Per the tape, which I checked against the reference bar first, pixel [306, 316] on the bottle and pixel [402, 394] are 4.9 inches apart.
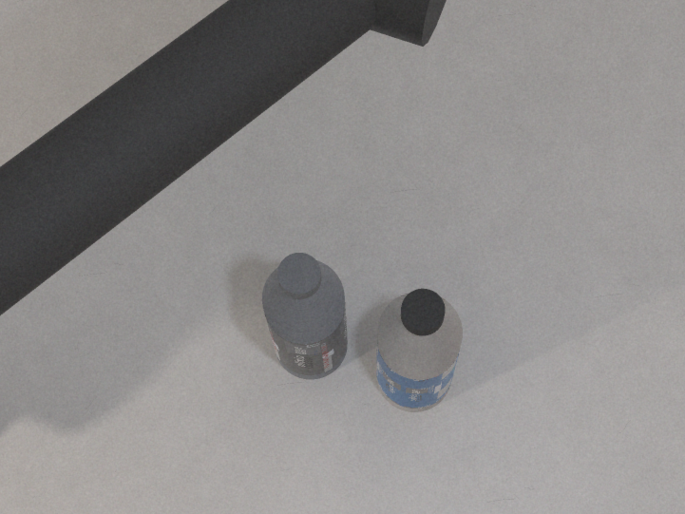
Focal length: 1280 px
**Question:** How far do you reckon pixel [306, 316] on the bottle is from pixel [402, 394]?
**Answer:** 4.9 inches

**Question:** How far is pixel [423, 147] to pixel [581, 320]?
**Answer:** 8 inches

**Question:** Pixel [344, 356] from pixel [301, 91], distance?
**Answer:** 9.7 inches

